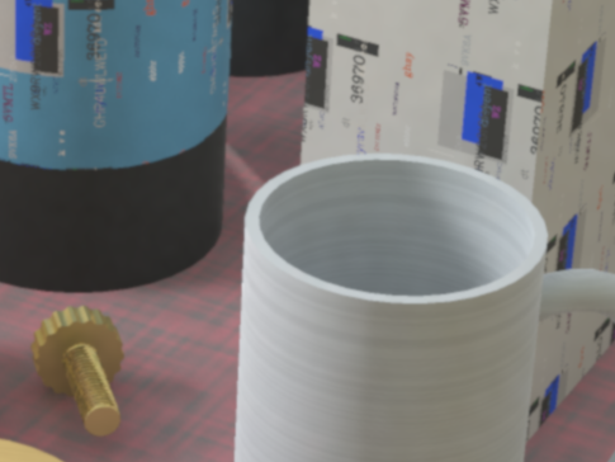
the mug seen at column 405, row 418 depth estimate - 658 mm.
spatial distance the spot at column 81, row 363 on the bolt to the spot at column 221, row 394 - 43 mm.
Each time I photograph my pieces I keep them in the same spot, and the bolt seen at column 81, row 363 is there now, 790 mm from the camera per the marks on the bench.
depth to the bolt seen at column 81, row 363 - 790 mm.
